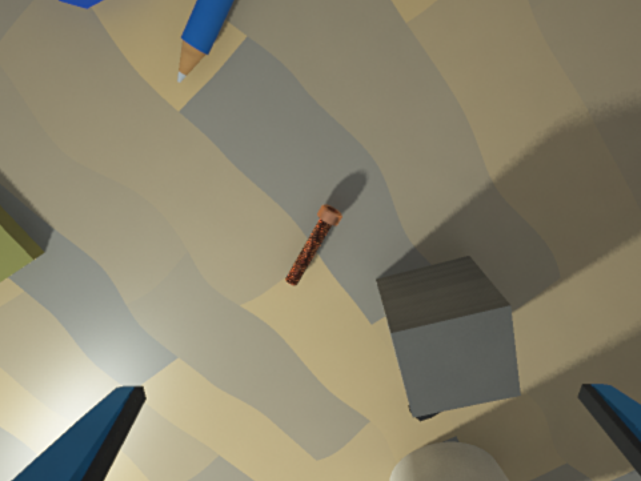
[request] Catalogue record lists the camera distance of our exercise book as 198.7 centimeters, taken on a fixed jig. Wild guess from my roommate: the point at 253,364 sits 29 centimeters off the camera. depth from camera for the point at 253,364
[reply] 19.1 centimeters
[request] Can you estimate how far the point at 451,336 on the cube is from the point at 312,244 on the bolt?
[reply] 6.2 centimeters
